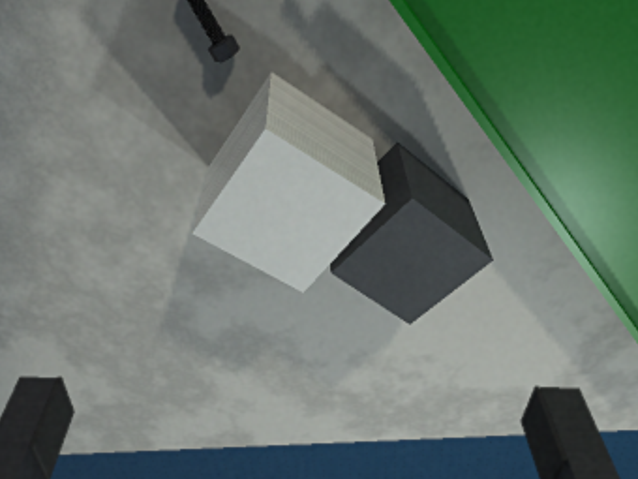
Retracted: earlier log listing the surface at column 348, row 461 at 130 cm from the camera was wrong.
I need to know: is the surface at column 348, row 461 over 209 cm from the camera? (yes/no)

No

